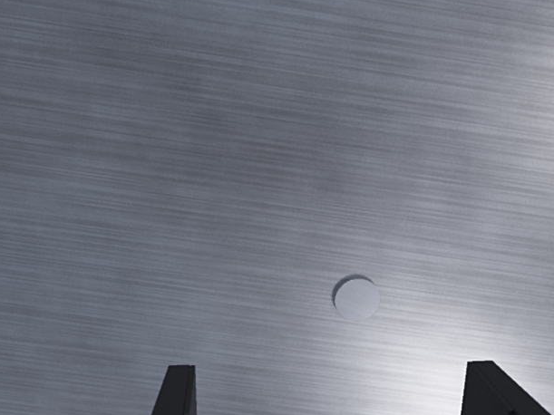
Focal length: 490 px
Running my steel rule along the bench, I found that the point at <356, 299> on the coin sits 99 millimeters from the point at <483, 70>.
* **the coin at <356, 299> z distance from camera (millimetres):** 201
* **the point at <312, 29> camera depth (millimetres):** 176
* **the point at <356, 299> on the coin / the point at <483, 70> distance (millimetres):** 99
